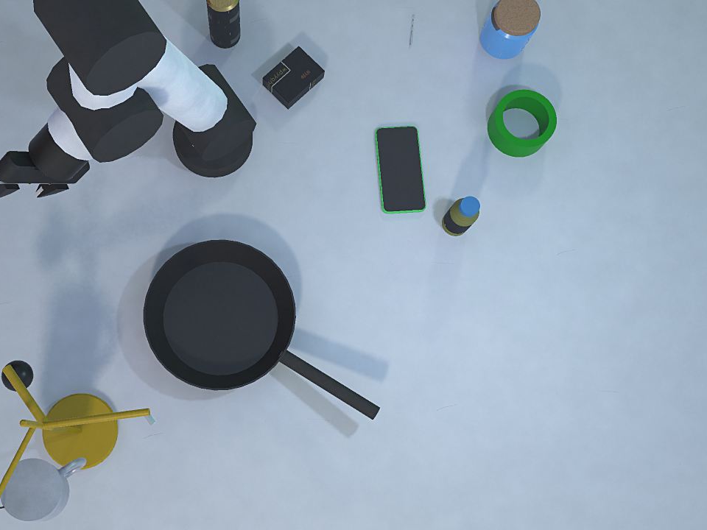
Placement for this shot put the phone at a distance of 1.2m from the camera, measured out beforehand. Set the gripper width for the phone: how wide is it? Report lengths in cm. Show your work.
Depth = 120.0 cm, as given
Edge pixels: (379, 171), (421, 167)
Span in pixels = √((421 − 379)² + (171 − 167)²) = 42 px
Focal length ≈ 850 px
True span = depth × span in pixels / focal length = 120.0 × 42 / 850 = 5.9 cm
